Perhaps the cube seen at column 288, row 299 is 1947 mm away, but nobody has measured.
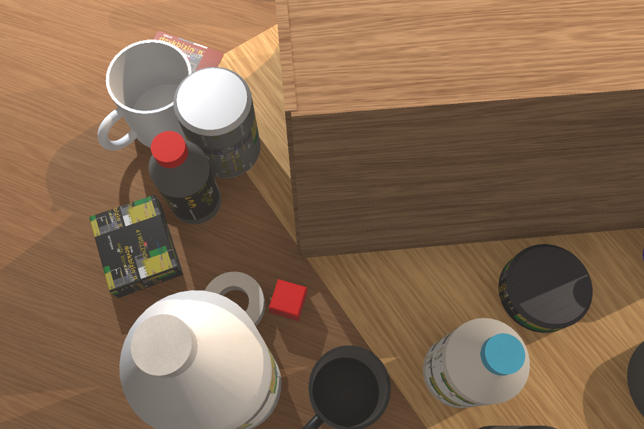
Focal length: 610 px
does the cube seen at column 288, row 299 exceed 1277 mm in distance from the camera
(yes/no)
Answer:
No
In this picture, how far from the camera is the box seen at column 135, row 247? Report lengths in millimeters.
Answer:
Seen from the camera, the box seen at column 135, row 247 lies at a depth of 608 mm.
